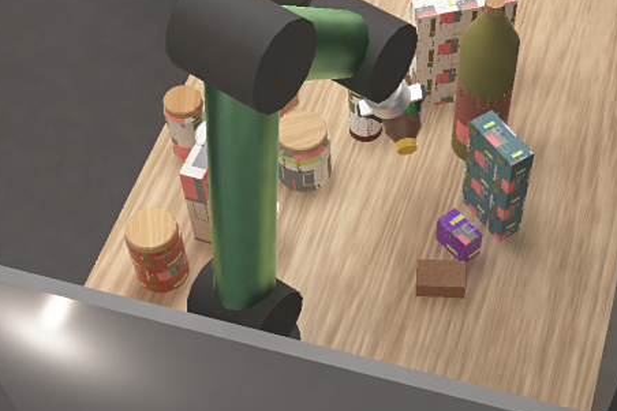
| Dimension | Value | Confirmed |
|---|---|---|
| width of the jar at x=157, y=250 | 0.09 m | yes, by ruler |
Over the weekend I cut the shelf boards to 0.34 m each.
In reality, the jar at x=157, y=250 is 0.09 m wide.
